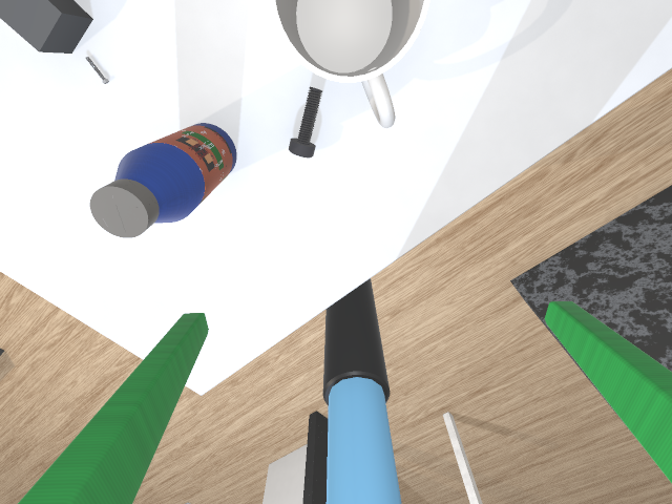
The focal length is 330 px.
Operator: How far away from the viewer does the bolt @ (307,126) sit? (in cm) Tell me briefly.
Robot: Estimated at 28.1 centimeters.
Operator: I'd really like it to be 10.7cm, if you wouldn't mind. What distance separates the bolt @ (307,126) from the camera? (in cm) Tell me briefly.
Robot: It's about 28.1 centimeters away.
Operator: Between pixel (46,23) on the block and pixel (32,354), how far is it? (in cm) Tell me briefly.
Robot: Close to 194.3 centimeters.
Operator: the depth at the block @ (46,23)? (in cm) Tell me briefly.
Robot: The camera is 23 centimeters from the block @ (46,23).
